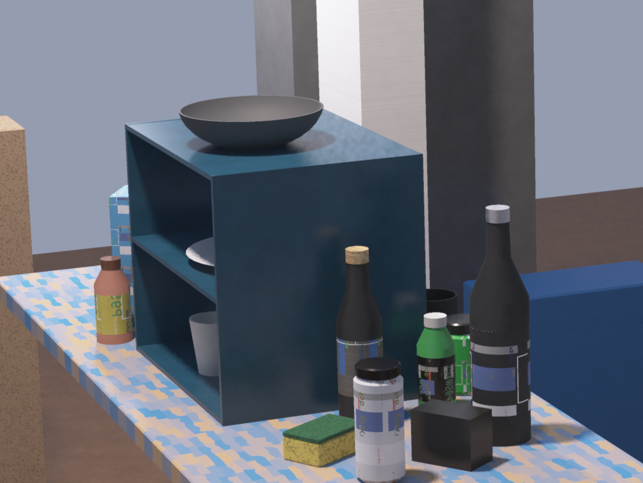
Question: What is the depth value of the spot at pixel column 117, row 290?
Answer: ~373 cm.

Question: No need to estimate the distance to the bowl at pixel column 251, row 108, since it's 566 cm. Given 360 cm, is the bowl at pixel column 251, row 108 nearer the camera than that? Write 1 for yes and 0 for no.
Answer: 0

